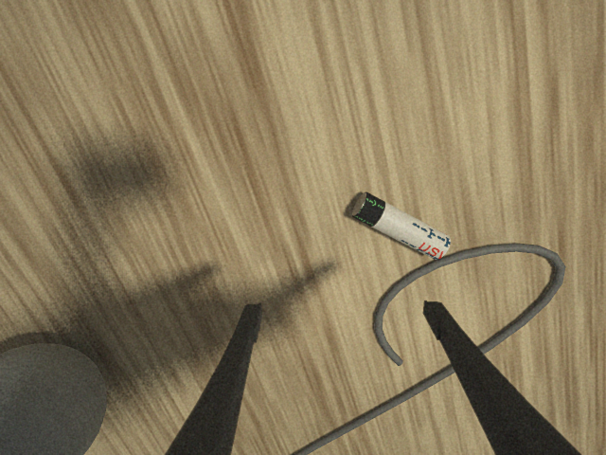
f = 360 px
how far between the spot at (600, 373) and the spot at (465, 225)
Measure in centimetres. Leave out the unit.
14.2
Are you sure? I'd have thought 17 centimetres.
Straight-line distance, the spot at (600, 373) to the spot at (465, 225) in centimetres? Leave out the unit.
14.2
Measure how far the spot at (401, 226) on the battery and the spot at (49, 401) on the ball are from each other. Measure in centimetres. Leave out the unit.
18.9
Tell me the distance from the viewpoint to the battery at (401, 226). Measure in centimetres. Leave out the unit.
17.6
